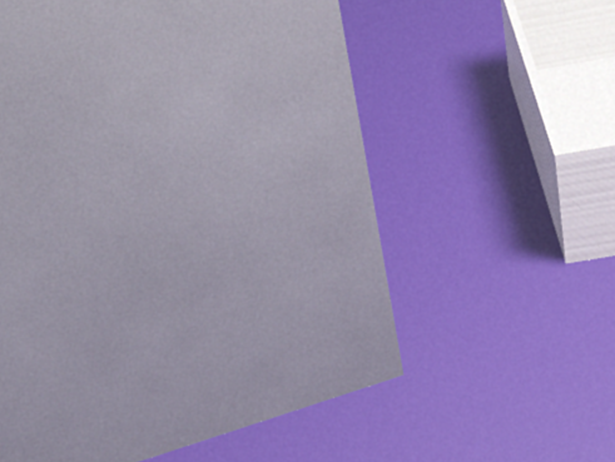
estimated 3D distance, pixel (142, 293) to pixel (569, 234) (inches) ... 5.5
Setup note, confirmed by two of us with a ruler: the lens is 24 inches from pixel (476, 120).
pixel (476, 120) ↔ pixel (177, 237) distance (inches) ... 7.2
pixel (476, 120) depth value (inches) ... 24
